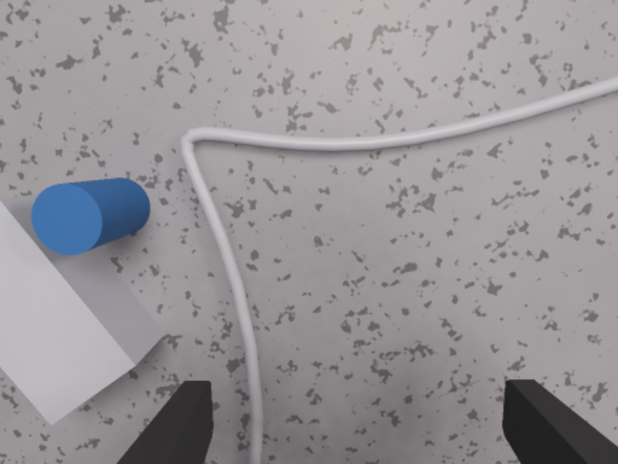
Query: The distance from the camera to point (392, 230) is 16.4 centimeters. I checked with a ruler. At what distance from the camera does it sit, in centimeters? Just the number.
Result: 16.4
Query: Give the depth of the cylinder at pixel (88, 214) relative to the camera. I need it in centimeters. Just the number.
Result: 13.1
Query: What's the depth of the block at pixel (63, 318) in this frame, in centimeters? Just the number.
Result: 14.6
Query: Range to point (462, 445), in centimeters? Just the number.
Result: 17.7
